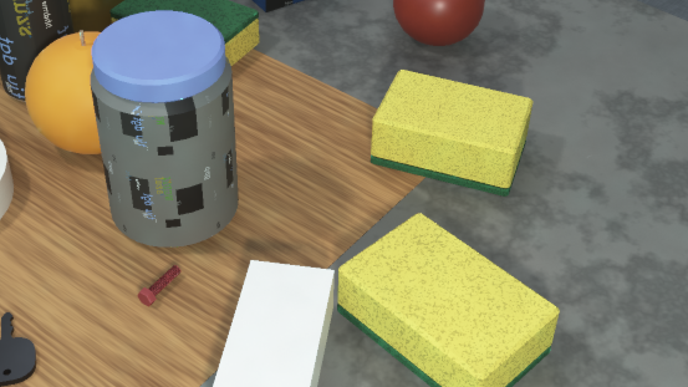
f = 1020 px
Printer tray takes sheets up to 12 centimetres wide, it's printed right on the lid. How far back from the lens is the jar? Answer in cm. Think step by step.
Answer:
True size ≈ 13.6 cm
Opposite edges: (150, 11), (187, 244)
Size in the image = √((187 - 150)² + (244 - 11)²) = 236 px
Distance = focal length × true size / size in the image = 1020 × 13.6 / 236 = 58.8 cm
